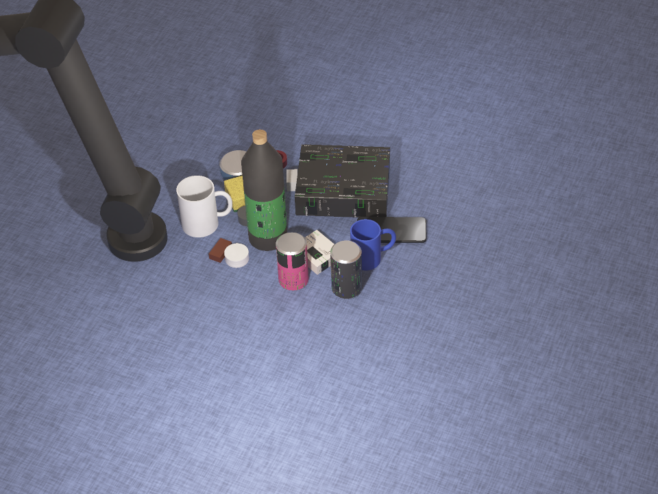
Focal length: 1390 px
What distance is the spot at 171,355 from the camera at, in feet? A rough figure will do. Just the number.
10
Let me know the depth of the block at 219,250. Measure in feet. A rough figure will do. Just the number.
10
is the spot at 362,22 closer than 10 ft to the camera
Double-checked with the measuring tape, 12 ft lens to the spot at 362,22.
No.
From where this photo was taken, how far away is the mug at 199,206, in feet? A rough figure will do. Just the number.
10
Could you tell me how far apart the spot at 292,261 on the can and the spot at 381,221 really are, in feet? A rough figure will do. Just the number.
1
